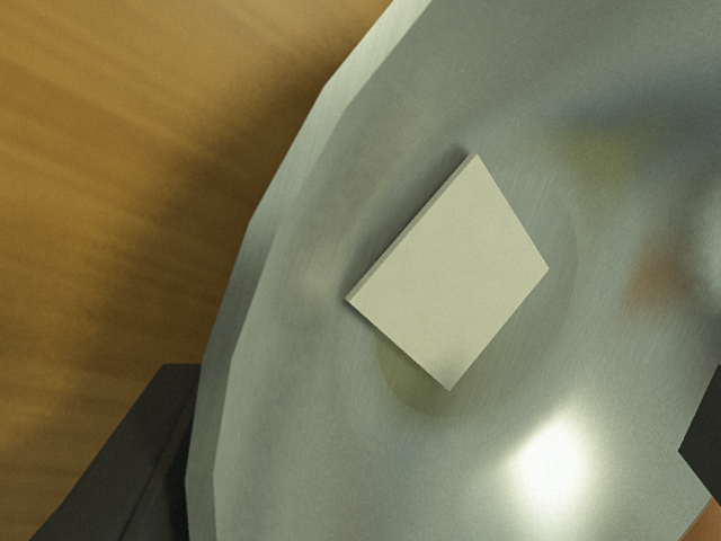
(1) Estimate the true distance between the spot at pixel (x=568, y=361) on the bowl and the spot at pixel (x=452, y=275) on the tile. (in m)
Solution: 0.07 m
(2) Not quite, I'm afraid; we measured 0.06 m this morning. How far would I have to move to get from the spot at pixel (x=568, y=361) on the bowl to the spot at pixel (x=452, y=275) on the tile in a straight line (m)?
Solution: 0.06 m
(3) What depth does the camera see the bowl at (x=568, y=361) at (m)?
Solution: 0.13 m
